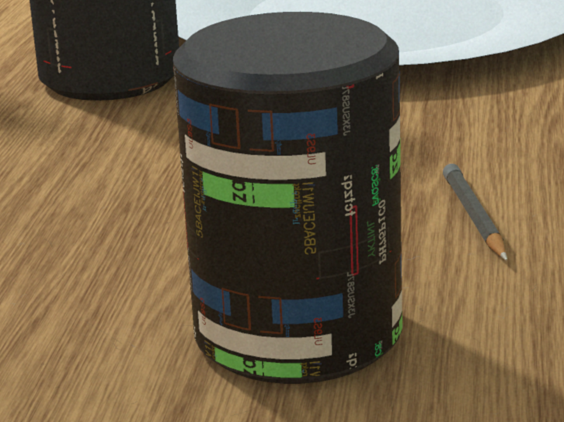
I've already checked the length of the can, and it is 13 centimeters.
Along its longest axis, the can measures 13 centimeters.
